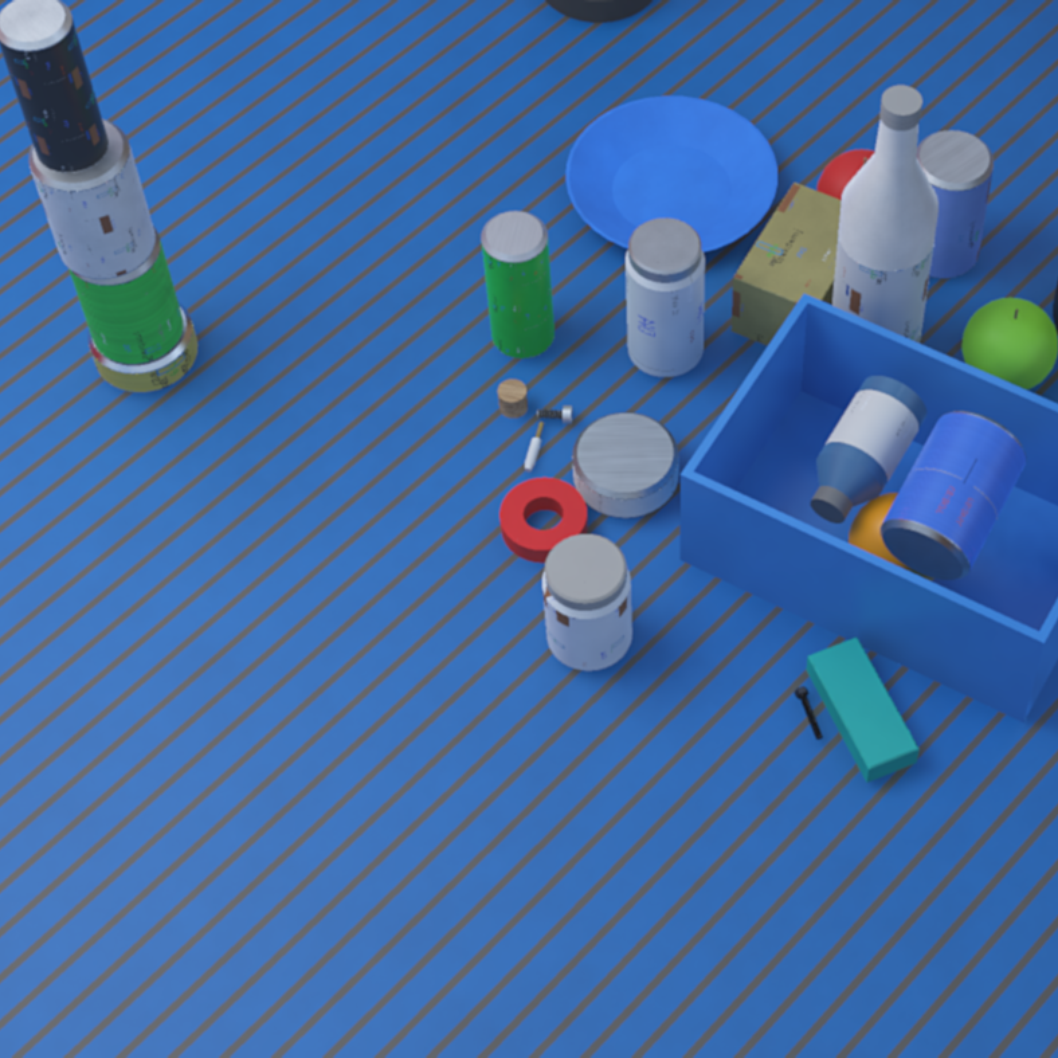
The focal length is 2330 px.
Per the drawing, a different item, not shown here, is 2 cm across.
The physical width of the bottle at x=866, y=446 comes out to 5 cm.
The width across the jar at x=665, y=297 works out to 6 cm.
